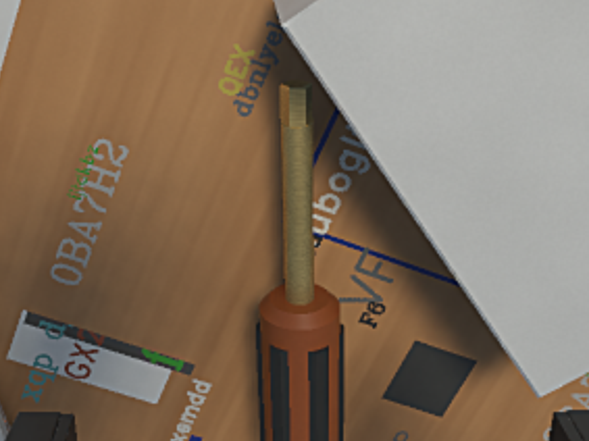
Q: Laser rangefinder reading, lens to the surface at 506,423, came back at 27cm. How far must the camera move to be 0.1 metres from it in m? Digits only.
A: 0.17
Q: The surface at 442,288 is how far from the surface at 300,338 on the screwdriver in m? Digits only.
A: 0.054
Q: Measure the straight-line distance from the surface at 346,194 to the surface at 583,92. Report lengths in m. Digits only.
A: 0.075
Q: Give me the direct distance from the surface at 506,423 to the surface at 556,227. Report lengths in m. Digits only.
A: 0.104
